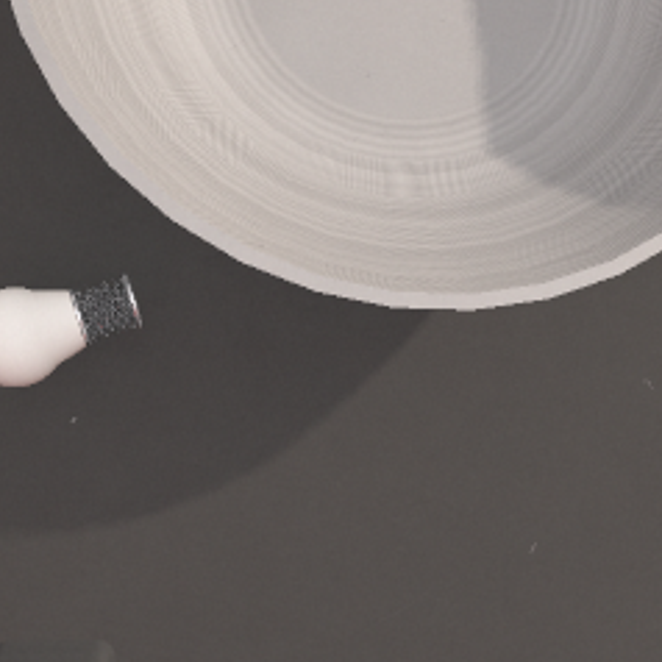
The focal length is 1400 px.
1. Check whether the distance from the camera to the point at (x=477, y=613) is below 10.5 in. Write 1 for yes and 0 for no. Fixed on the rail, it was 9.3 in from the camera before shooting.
1
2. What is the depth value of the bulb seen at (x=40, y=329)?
8.7 in
